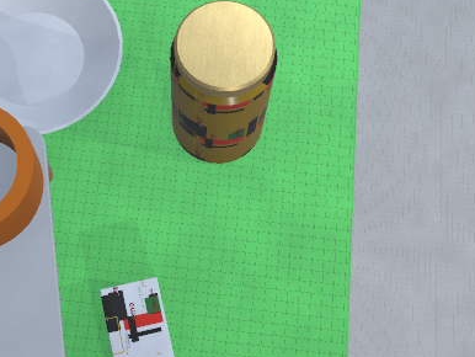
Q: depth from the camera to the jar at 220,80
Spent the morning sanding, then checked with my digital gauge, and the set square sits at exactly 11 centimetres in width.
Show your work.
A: Real size ≈ 7.1 cm
Opposite edges: (171, 81), (272, 81)
Size in pixels = 272 - 171 = 101 px
Focal length ≈ 900 px
Depth = focal length * real size / size in pixels = 900 * 7.1 / 101 = 63.3 cm
